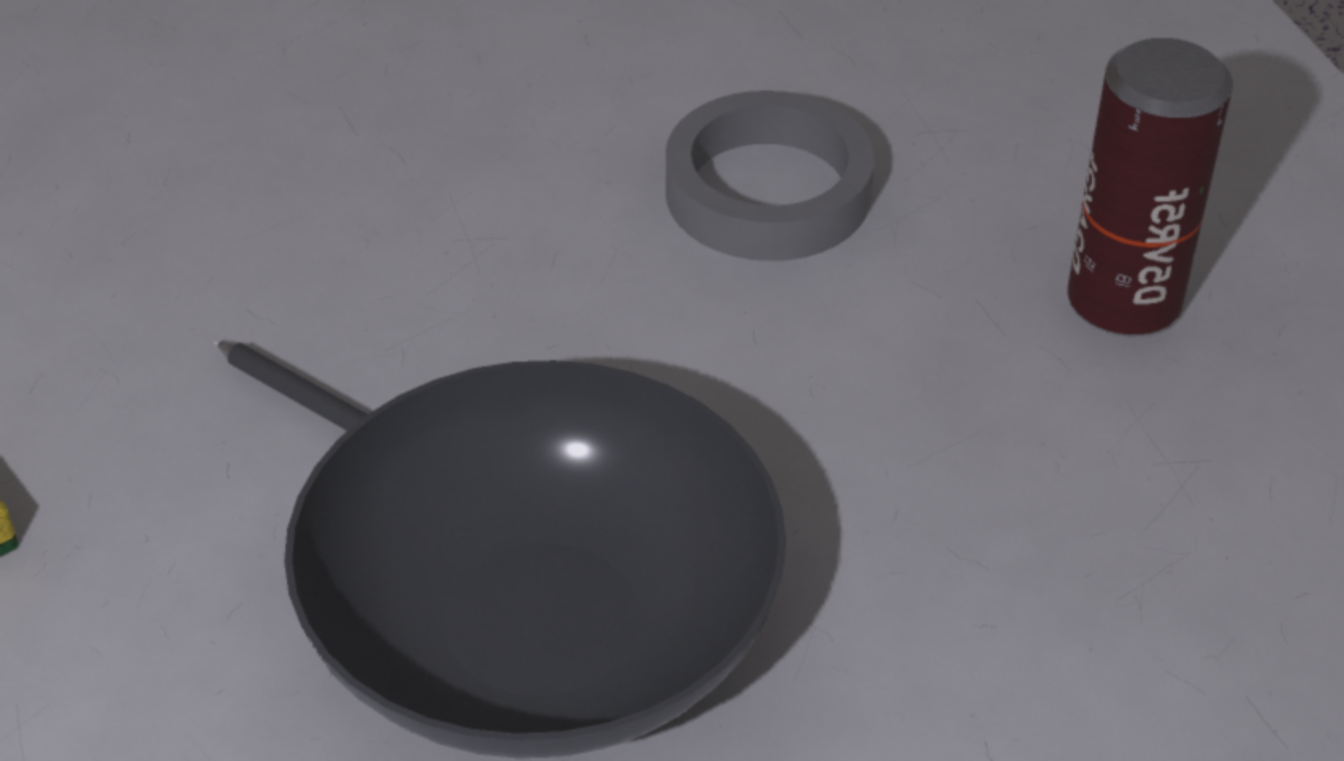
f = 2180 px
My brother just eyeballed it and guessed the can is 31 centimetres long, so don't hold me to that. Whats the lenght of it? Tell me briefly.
Along its longest axis, the can measures 13.8 centimetres.
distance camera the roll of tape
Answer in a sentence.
The distance from the camera to the roll of tape is 101.5 centimetres.
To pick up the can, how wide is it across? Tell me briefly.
For the can, the width is 5.2 centimetres.
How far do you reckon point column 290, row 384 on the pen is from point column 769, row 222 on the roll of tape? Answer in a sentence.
Measured point to point, point column 290, row 384 on the pen and point column 769, row 222 on the roll of tape are 23.3 centimetres apart.
